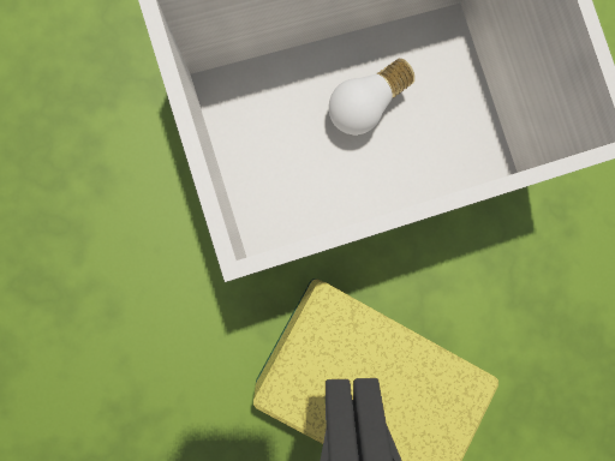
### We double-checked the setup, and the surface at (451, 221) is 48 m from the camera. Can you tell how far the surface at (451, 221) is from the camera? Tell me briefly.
Roughly 0.208 m. The 48 m figure must have the wrong number or unit.

